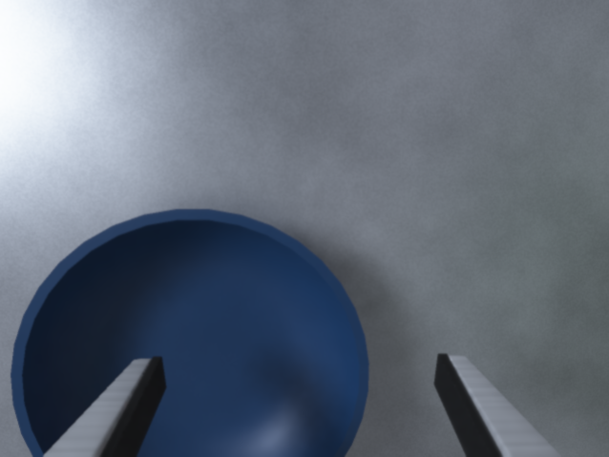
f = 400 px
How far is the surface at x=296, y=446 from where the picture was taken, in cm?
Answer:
13.3 cm.
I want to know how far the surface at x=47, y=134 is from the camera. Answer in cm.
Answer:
12.8 cm.
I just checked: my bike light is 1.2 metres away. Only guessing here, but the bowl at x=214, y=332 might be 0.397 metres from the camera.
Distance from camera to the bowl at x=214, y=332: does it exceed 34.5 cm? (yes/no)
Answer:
No.
